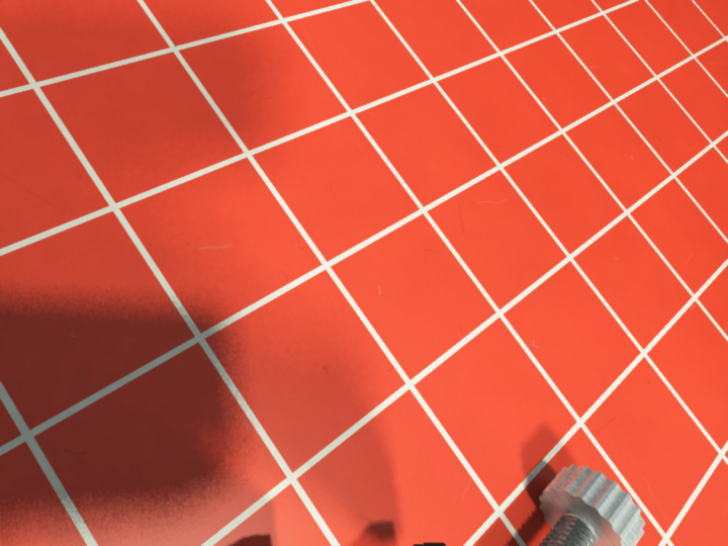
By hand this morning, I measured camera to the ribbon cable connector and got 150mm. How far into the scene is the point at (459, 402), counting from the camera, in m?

0.158 m

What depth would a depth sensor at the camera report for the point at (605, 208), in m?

0.214 m

